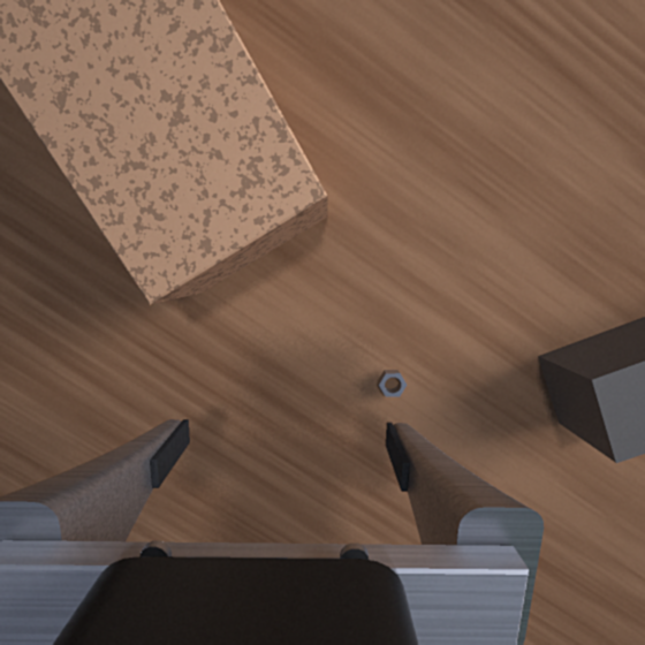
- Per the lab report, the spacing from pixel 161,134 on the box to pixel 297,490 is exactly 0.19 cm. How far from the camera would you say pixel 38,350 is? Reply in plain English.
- About 0.19 m.
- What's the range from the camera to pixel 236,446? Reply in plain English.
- The camera is 0.197 m from pixel 236,446.
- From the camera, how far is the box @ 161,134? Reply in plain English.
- Approximately 0.118 m.
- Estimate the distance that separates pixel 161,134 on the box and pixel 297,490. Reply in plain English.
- Roughly 0.187 m. The 0.19 cm figure must have the wrong number or unit.
